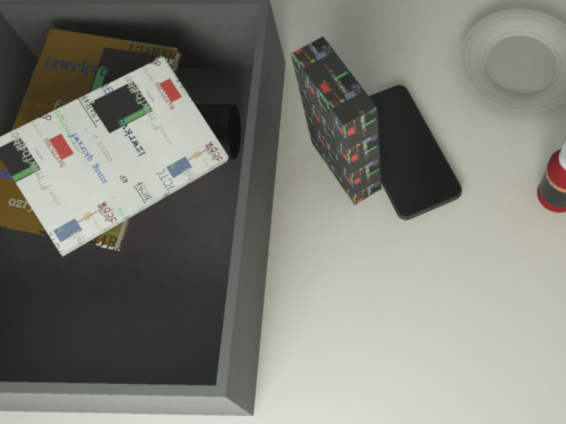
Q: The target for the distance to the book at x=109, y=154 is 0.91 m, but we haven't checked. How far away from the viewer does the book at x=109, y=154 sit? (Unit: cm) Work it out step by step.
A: Physical size: about 12.2 cm
Endpoints: (79, 98), (143, 208)
Size in pixels = sqrt((143 - 79)^2 + (208 - 98)^2) = 127 px
Focal length: about 700 px
Distance = focal length * physical size / size in pixels = 700 * 12.2 / 127 = 67.2 cm
